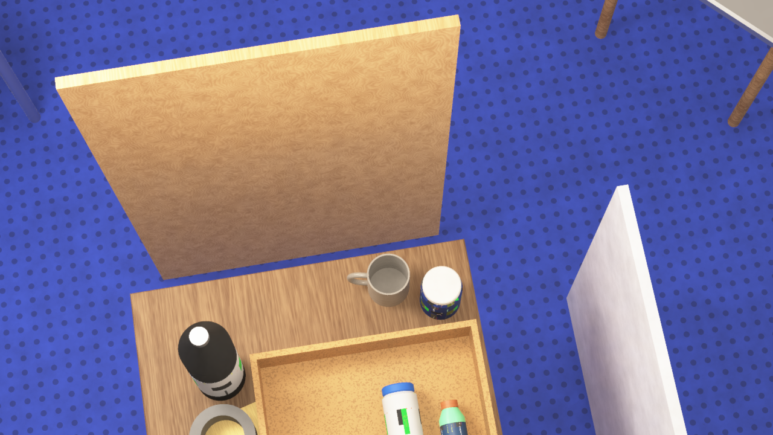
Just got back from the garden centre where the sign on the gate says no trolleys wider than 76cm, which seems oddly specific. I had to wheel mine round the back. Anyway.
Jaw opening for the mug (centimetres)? 9cm.
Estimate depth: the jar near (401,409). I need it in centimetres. 247cm.
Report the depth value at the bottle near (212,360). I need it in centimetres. 230cm.
